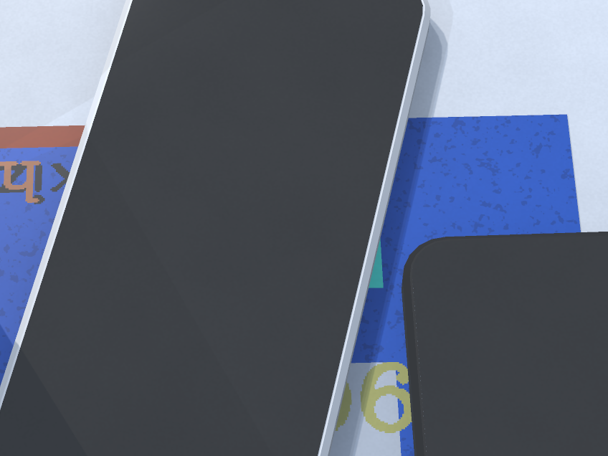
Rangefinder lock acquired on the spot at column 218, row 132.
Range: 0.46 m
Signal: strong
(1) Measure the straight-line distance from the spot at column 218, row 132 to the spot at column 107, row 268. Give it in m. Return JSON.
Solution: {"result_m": 0.04}
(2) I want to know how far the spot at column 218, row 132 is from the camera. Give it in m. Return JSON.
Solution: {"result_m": 0.46}
